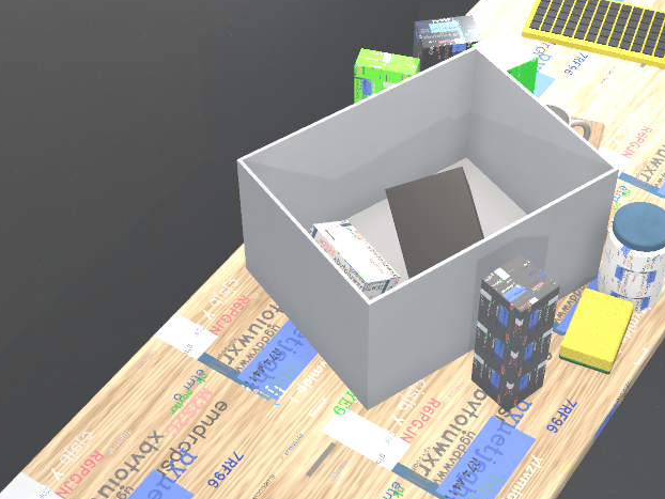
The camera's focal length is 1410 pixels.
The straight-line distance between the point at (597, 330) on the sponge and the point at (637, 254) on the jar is 0.12 metres.
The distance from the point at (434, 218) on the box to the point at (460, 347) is 0.18 metres.
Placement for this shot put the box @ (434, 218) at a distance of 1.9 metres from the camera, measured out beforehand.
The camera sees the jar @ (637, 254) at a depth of 1.87 metres.
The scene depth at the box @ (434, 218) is 1.9 metres.
